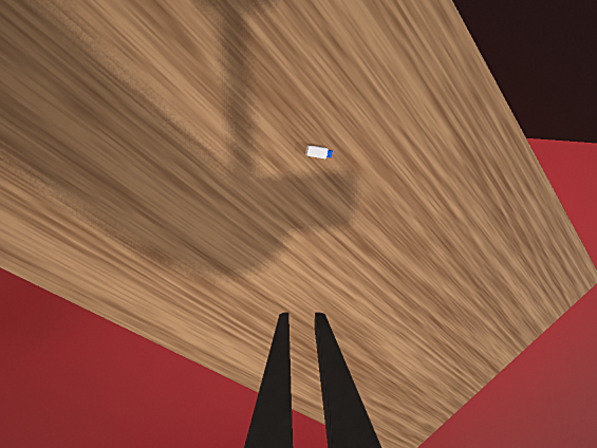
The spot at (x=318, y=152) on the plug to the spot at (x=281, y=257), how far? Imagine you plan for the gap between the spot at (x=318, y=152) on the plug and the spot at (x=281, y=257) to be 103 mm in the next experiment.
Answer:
132 mm
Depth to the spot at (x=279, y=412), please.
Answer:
104 mm
